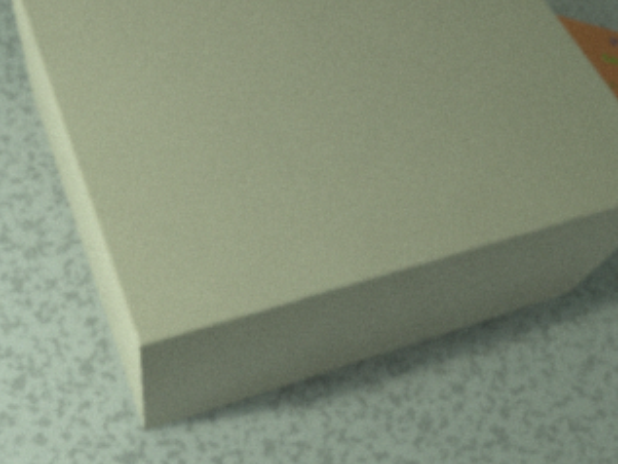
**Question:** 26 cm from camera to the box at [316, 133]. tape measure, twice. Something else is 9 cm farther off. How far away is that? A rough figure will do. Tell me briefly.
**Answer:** It works out to 35 cm.

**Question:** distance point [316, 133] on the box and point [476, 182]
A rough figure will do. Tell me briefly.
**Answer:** A straight line from point [316, 133] on the box to point [476, 182] would be 6 cm long.

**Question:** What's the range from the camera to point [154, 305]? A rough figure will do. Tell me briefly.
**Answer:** The camera sees point [154, 305] at a depth of 21 cm.

